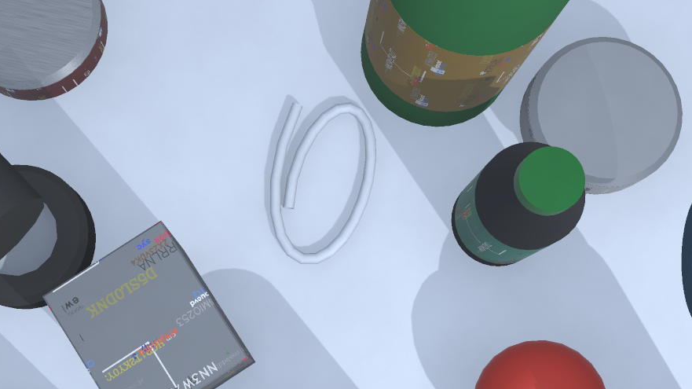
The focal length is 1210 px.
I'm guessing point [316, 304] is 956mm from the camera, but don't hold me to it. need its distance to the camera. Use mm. 686mm
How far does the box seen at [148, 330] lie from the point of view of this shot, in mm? 549mm
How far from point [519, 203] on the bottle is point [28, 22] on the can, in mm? 292mm
